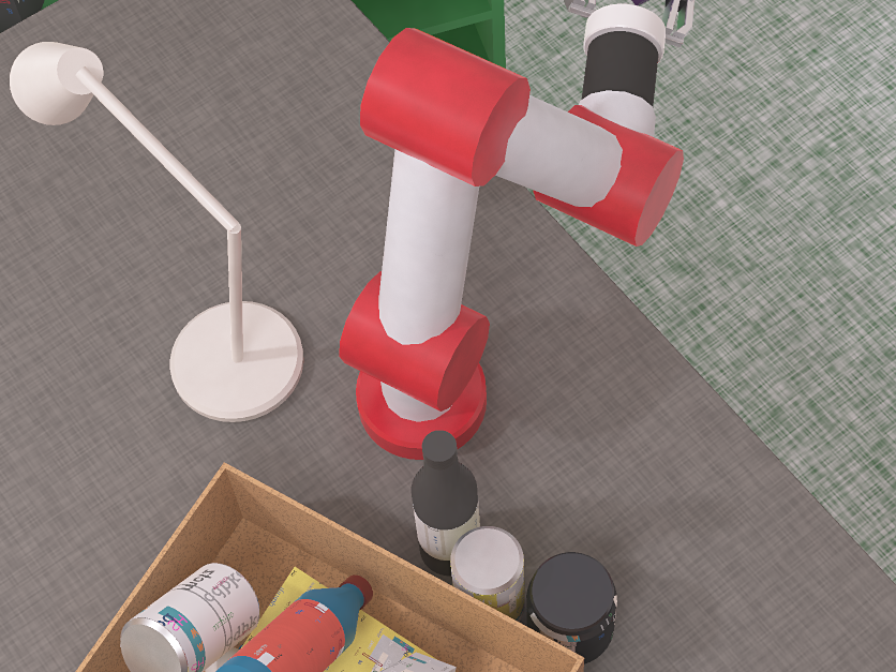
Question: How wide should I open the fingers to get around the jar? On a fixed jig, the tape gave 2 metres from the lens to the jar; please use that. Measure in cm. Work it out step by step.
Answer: Distance: about 200.0 cm, as given
Endpoints: (534, 575), (613, 627)
Span in pixels = sqrt((613 - 534)^2 + (627 - 575)^2) = 95 px
Focal length: about 1840 px
Real span = distance * span in pixels / focal length = 200.0 * 95 / 1840 = 10.3 cm
